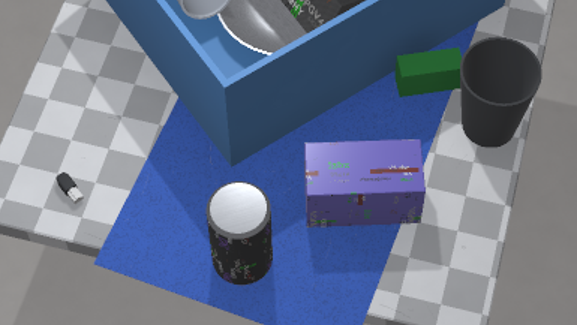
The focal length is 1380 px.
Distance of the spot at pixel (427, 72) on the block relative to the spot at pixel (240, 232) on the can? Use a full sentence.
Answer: A string stretched from the spot at pixel (240, 232) on the can to the spot at pixel (427, 72) on the block would measure 1.1 feet.
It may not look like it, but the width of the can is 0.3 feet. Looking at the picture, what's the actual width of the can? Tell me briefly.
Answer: The can has a width of 0.3 feet.
